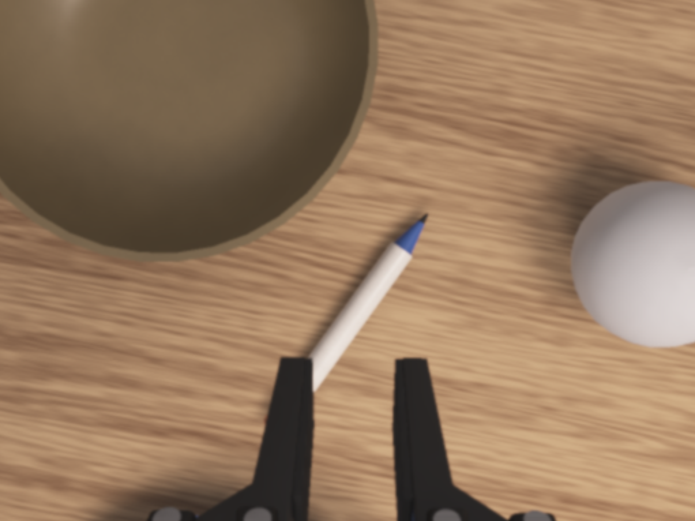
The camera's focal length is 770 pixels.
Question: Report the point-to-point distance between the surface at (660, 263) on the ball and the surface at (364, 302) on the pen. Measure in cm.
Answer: 10.3

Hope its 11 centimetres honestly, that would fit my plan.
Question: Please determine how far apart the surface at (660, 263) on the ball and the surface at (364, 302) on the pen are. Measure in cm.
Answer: 10.3

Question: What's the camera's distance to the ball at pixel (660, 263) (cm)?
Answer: 23.6

